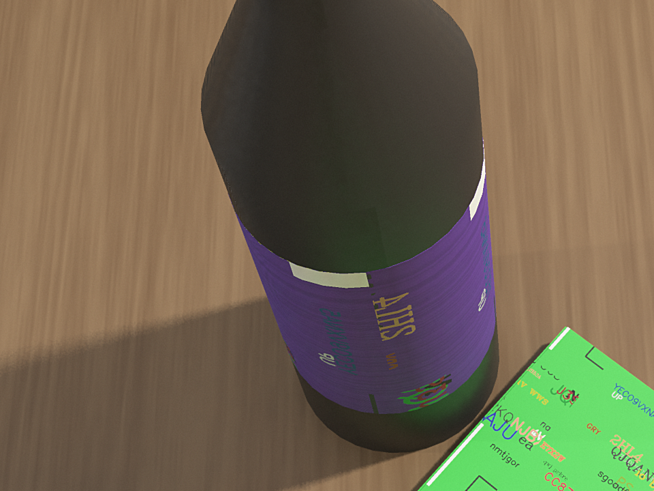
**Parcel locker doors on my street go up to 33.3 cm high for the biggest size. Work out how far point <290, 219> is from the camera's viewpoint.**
41.7 cm

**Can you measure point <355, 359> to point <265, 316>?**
11.3 cm

